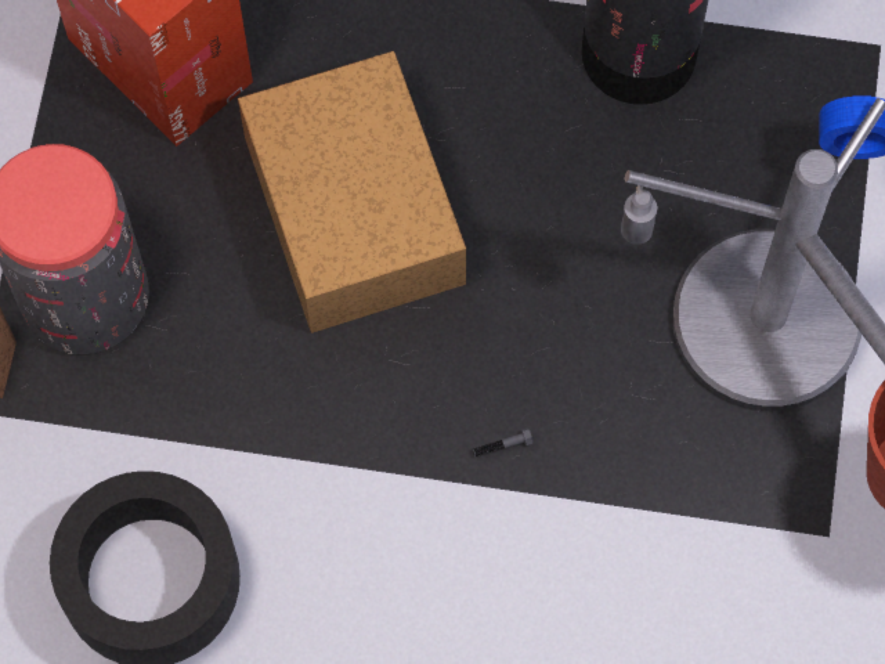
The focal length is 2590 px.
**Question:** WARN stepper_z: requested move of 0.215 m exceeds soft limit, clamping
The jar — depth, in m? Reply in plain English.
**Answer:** Depth: 1.5 m.

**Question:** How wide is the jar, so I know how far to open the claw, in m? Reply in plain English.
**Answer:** It measures about 0.08 m.

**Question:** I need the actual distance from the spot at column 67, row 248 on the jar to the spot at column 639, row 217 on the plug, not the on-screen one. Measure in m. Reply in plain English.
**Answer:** Around 0.33 m, point to point.

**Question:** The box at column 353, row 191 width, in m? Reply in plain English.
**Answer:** Looks like 0.11 m.

